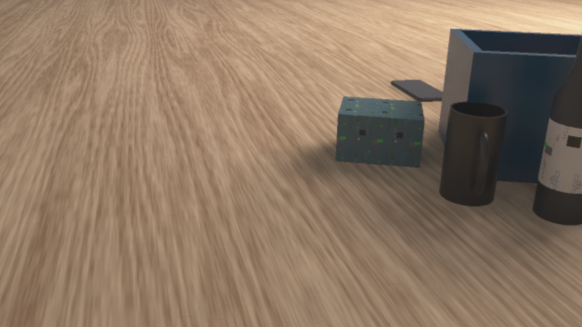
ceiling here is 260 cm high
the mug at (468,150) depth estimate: 64.9 cm
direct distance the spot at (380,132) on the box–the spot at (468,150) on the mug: 15.1 cm
